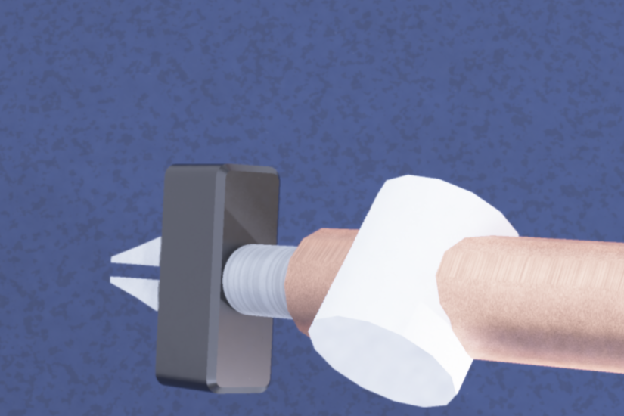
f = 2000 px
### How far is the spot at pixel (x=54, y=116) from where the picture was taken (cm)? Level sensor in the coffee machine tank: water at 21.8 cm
The spot at pixel (x=54, y=116) sits about 256.2 cm away.

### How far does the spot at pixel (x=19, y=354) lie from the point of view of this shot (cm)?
About 240 cm.

